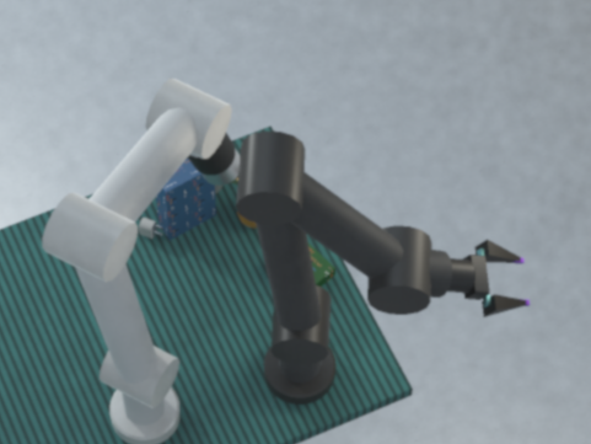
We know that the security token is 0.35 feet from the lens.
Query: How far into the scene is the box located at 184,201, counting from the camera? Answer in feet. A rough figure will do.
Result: The camera depth at the box located at 184,201 is 11 feet.
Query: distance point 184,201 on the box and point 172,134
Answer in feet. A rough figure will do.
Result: Measured point to point, point 184,201 on the box and point 172,134 are 2 feet apart.
